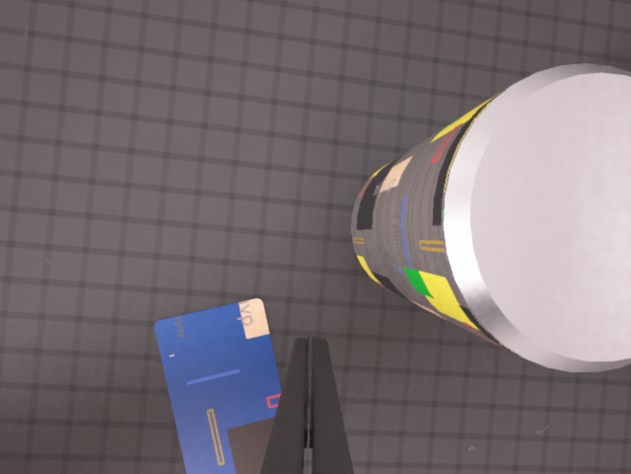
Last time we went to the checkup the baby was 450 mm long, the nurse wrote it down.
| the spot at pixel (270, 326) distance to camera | 183 mm. |
